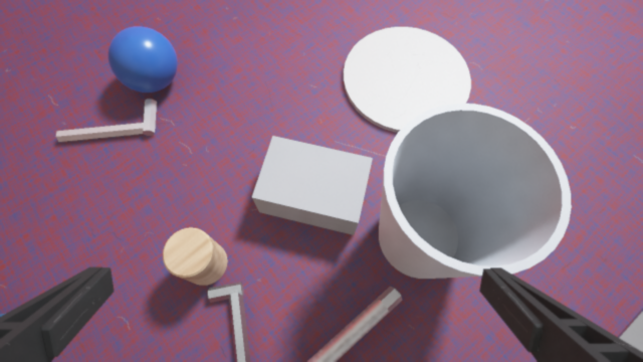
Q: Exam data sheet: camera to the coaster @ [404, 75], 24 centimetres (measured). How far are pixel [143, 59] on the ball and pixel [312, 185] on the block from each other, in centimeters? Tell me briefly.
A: 12 centimetres
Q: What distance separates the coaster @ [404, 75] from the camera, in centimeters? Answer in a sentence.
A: That's 24 centimetres.
